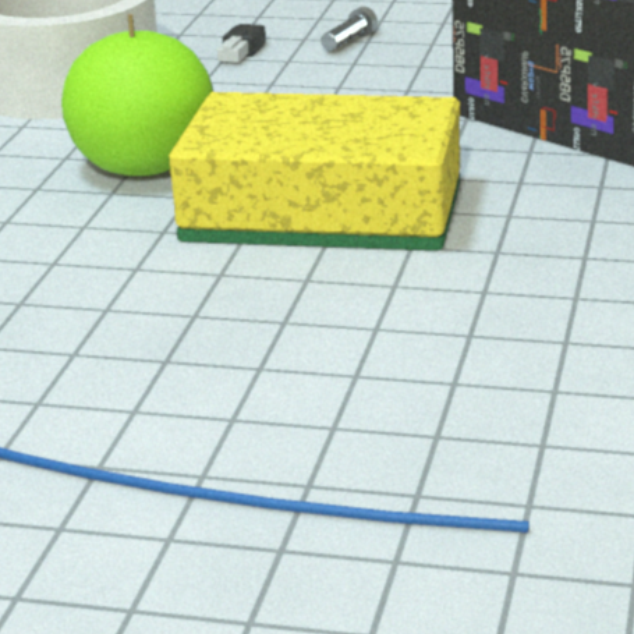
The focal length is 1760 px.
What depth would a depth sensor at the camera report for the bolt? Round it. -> It's about 94 cm away.
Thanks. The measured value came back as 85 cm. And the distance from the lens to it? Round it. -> It's 85 cm.
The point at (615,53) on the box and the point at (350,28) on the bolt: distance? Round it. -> 19 cm
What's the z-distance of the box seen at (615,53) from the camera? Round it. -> The camera is 70 cm from the box seen at (615,53).
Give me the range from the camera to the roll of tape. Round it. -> 77 cm from the camera.
